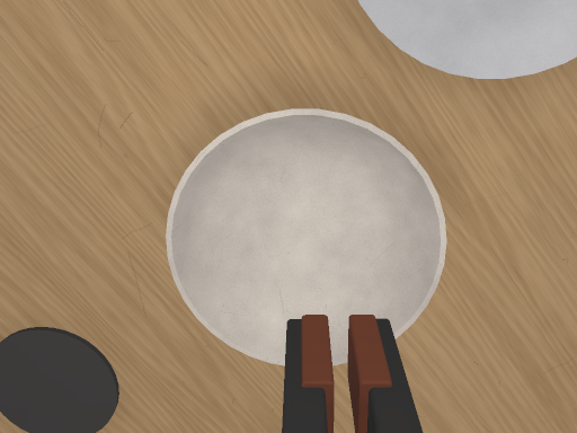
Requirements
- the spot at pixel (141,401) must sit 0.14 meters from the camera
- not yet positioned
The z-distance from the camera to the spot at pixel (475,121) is 0.292 meters.
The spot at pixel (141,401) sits 0.37 meters from the camera.
